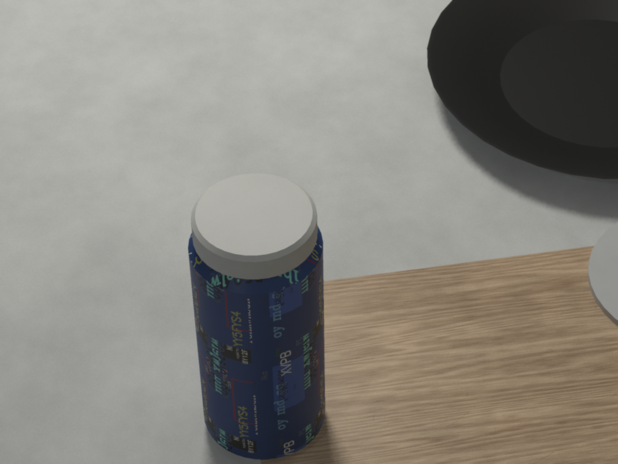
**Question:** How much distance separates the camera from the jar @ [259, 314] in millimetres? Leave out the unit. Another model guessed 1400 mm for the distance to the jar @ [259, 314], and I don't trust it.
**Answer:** 741

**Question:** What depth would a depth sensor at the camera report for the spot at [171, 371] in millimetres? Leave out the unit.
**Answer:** 866

